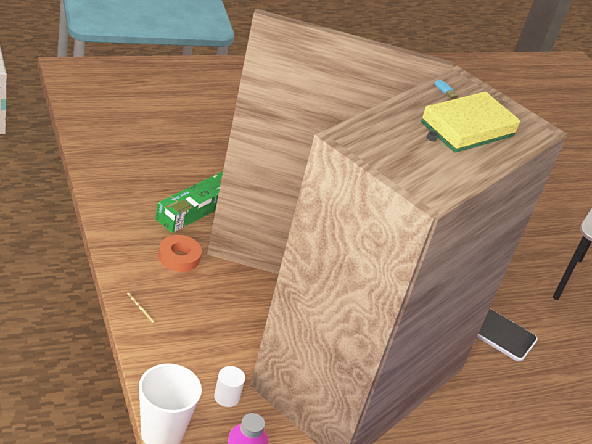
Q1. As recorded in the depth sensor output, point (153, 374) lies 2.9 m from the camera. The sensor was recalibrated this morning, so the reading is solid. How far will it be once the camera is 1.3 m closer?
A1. 1.6 m

